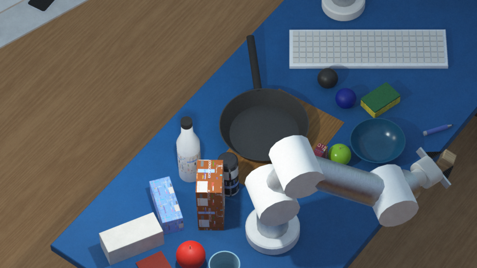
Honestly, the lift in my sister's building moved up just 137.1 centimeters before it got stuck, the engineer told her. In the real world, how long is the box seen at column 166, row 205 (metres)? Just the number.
0.15
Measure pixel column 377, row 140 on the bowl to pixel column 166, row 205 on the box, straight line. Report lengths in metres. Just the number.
0.6
